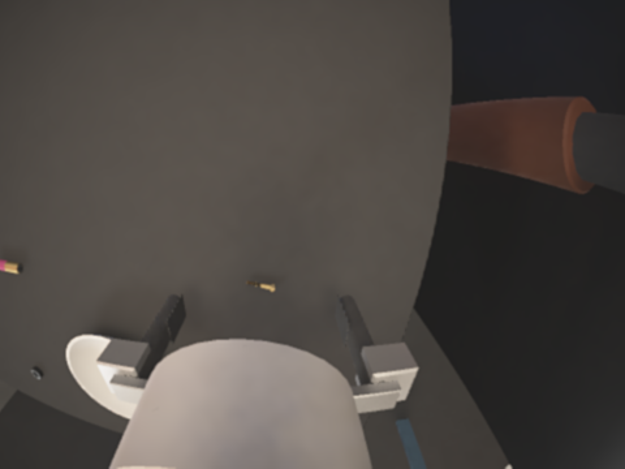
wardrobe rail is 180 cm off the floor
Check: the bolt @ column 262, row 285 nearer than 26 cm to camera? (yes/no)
yes
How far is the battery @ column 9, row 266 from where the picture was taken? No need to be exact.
That's 15 cm.
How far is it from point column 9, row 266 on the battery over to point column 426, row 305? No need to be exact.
Estimated: 76 cm.
